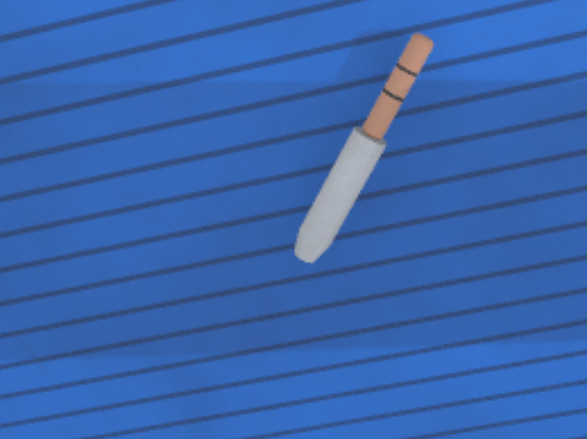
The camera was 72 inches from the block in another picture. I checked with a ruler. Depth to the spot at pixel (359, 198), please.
around 11 inches

